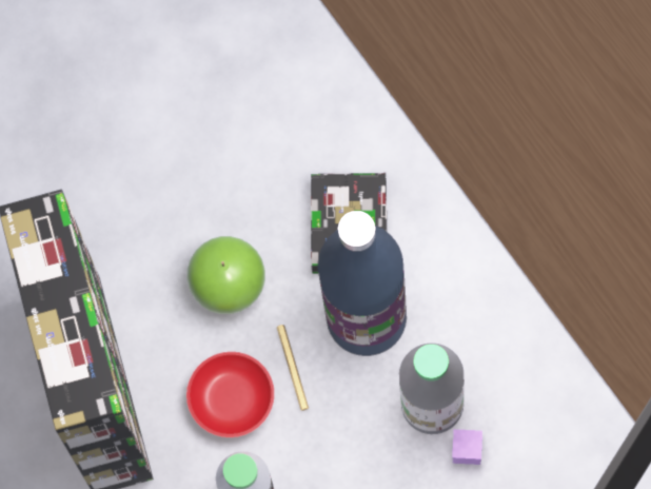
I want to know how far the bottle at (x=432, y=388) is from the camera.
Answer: I'd estimate 9 ft.
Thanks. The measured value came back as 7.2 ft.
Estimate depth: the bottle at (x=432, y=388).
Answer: That's given as 7.2 ft.
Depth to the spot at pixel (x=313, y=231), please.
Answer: The camera is 7.6 ft from the spot at pixel (x=313, y=231).
